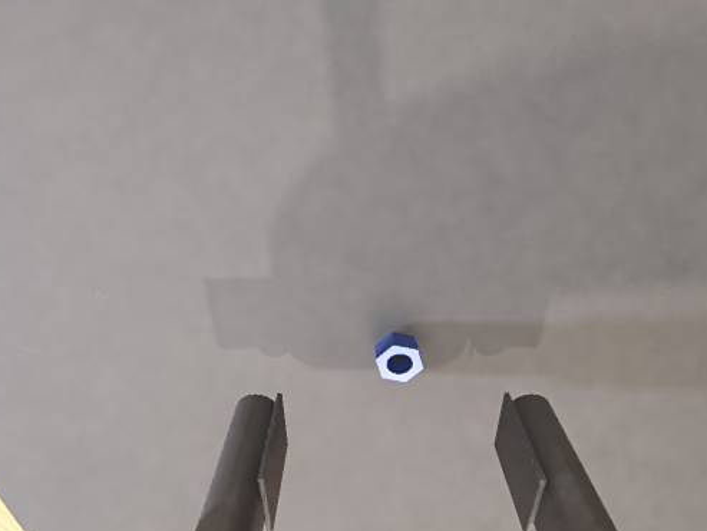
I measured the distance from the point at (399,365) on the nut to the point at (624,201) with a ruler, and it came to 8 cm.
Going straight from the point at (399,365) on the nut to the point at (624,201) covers 8 cm.
